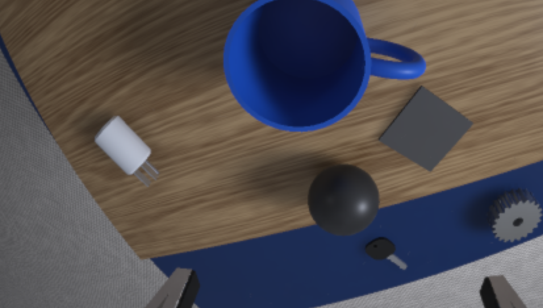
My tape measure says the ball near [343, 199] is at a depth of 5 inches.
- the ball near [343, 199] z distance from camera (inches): 5
